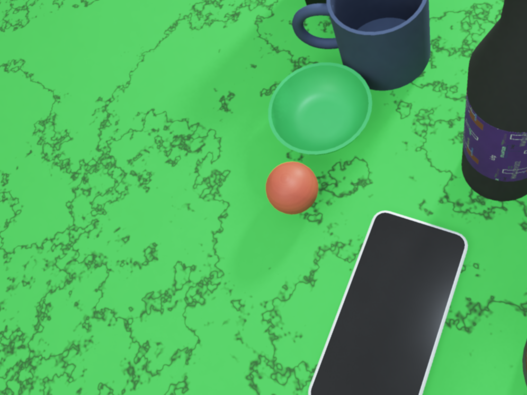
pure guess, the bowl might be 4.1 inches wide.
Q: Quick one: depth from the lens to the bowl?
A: Approximately 19.9 inches
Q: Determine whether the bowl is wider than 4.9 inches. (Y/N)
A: N
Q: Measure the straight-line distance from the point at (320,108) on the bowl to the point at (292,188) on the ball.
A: Approximately 3.9 inches
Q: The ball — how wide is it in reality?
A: Approximately 1.6 inches
